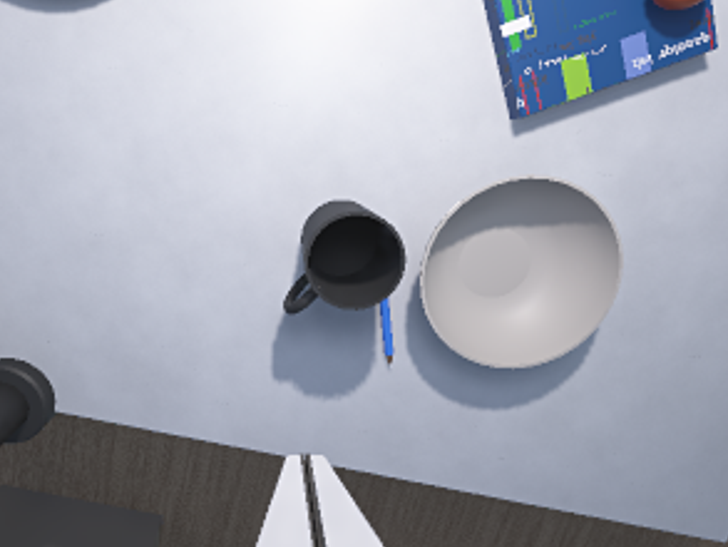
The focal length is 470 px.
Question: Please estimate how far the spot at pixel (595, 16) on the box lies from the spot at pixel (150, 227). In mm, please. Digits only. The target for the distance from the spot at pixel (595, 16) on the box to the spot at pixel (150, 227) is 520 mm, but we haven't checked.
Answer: 421

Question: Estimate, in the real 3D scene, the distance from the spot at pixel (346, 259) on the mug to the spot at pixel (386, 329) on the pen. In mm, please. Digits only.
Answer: 80

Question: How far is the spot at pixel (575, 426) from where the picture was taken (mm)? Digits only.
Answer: 543

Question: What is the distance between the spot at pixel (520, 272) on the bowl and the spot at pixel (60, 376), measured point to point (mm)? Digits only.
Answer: 476

